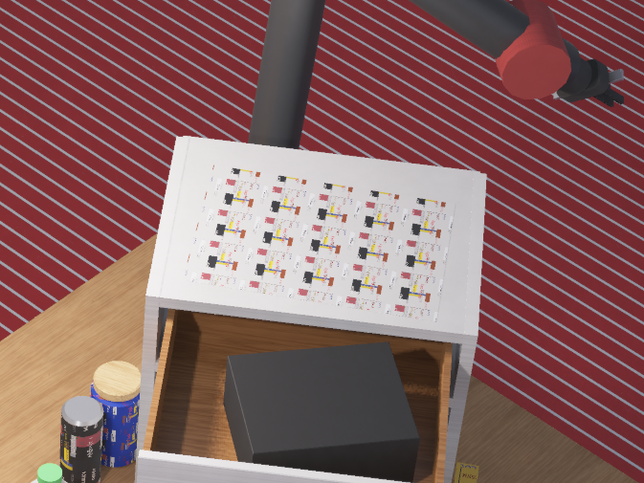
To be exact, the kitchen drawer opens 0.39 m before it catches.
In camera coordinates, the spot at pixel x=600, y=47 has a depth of 5.65 m.
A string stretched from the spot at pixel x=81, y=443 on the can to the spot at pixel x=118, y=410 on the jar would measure 0.07 m.
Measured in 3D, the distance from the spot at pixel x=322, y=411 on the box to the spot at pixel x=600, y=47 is 2.88 m.
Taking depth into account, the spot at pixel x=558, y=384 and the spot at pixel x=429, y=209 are 1.79 m apart.
